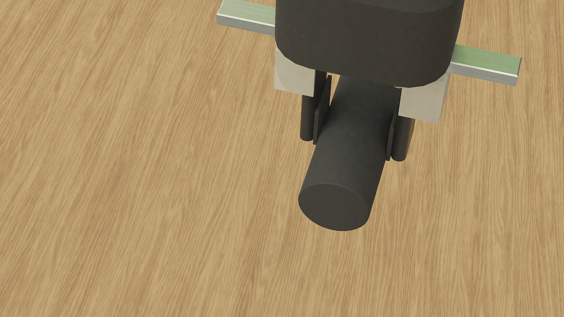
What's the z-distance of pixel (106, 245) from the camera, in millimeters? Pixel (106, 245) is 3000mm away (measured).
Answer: 3000
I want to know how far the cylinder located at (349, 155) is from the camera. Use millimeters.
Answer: 696
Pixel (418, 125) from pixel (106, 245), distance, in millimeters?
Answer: 919
